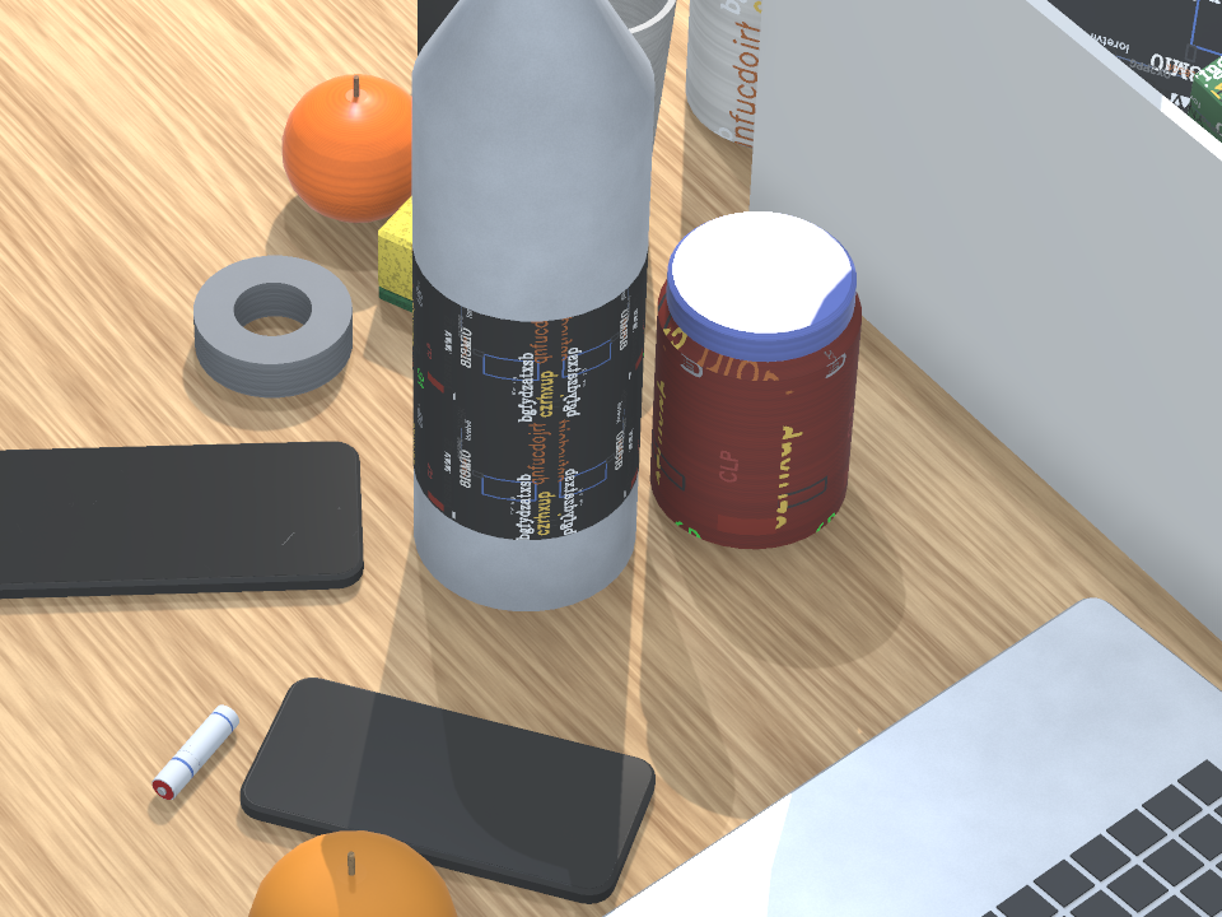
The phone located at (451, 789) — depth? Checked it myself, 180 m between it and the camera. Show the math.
180 m can't be right, so I'll go by the picture.
Physical size ≈ 14.5 cm
Opposite edges: (264, 741), (634, 836)
Size in the image = √((634 − 264)² + (836 − 741)²) = 382 px
Focal length ≈ 4710 px
Distance = focal length × physical size ÷ size in the image = 4710 × 14.5 ÷ 382 = 178.8 cm
